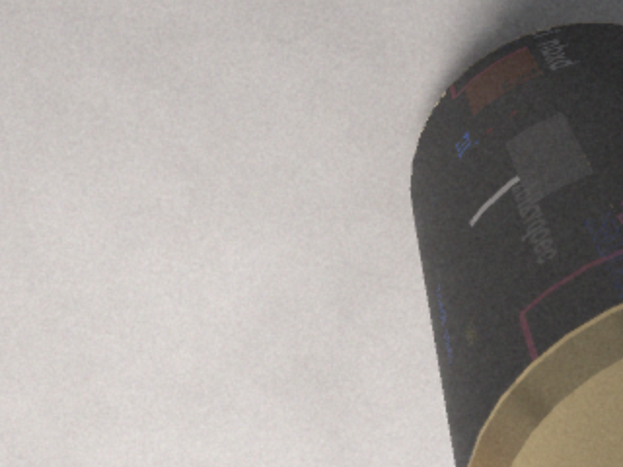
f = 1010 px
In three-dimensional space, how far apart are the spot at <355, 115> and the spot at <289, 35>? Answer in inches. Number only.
0.9
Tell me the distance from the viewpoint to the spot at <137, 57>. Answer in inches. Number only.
8.8
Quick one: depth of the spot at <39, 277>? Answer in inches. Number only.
9.9
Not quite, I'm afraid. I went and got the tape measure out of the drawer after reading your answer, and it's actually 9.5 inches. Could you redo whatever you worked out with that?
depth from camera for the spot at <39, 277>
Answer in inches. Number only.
9.5
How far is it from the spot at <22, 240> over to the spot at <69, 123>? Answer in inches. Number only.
1.3
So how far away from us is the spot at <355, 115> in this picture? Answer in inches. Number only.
8.7
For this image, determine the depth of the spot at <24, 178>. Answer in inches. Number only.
9
